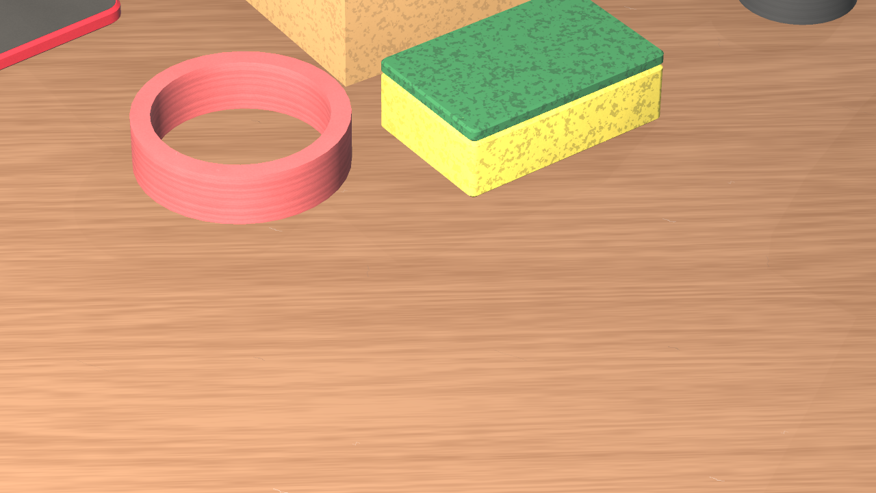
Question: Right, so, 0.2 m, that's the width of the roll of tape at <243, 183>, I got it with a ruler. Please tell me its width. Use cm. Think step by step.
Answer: Actual span ≈ 20.0 cm, as given
So the width is 20.0 cm.
